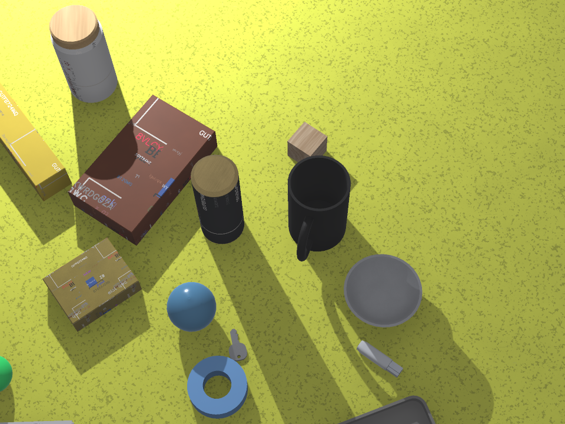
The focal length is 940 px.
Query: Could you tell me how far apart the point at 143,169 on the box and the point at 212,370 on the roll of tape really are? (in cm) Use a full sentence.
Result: The distance from the point at 143,169 on the box to the point at 212,370 on the roll of tape is 26.5 cm.
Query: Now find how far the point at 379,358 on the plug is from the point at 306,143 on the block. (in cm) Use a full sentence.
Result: Between the point at 306,143 on the block and the point at 379,358 on the plug, the distance is 28.1 cm.
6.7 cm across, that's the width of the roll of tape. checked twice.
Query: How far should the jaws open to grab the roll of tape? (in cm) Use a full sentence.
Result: Measured across, the roll of tape comes to 6.7 cm.
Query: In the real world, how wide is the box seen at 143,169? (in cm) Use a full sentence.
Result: The span of the box seen at 143,169 from edge to edge is 10.5 cm.
